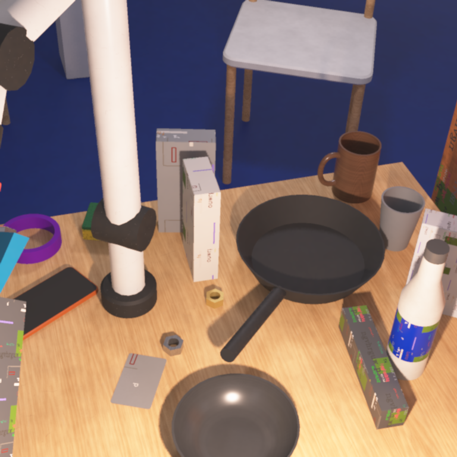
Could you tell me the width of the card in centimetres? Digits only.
5.4
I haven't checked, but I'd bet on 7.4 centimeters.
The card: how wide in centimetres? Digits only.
5.4
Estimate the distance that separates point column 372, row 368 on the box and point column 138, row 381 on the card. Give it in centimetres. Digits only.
31.9
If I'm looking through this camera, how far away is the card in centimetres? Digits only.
104.4
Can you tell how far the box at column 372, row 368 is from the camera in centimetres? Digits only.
104.9
